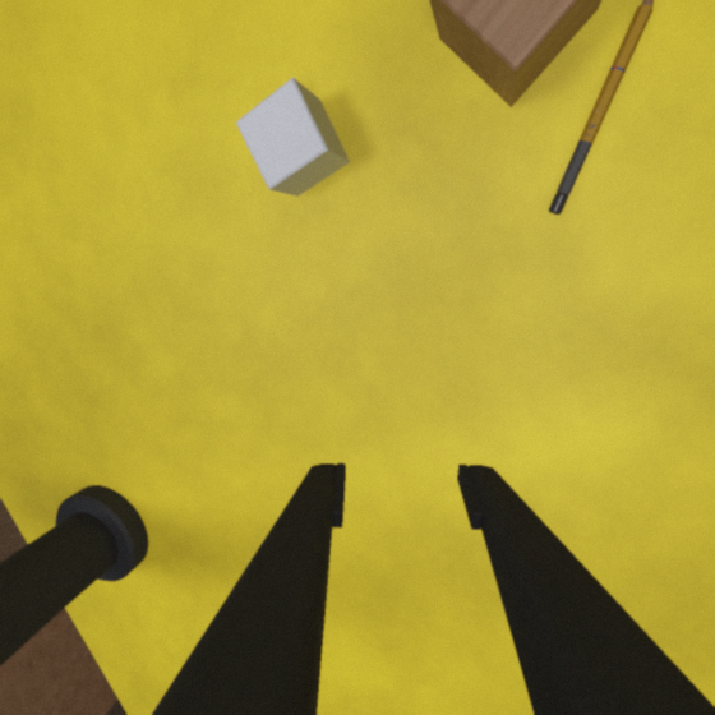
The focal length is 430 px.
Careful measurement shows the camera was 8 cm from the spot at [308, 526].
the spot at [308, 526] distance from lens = 8 cm
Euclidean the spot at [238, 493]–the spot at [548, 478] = 21 cm
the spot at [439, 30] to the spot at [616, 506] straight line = 25 cm
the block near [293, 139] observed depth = 20 cm
